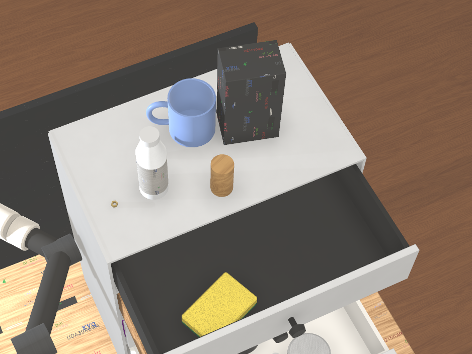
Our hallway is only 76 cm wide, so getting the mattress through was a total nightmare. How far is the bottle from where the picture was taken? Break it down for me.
True size ≈ 4.5 cm
Edge pixels: (136, 164), (166, 161)
Size in the image = √((166 - 136)² + (164 - 161)²) = 30 px
Focal length ≈ 940 px
Distance from the camera = focal length × true size / size in the image = 940 × 4.5 / 30 = 141.0 cm
